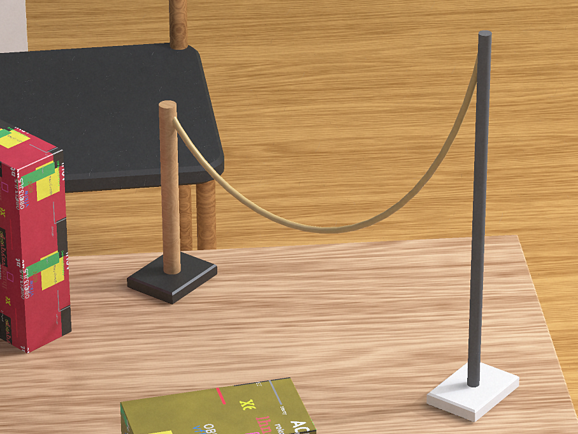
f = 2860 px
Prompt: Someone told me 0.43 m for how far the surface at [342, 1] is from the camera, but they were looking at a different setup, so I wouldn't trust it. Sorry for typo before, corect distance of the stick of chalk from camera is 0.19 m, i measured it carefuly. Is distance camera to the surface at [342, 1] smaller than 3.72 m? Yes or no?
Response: No.

